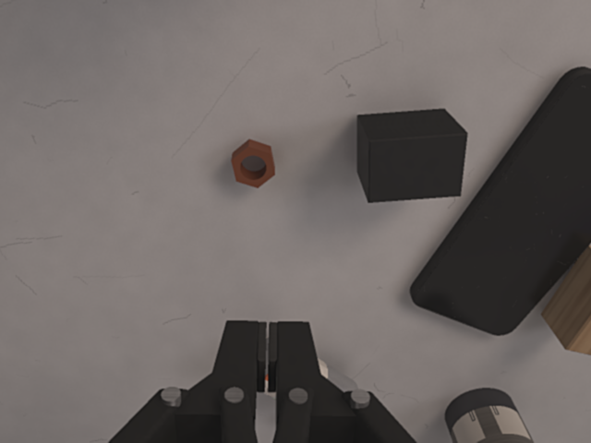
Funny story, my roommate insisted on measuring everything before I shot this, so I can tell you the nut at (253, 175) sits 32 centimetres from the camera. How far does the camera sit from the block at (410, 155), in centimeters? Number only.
27.8

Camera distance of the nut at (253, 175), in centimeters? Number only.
32

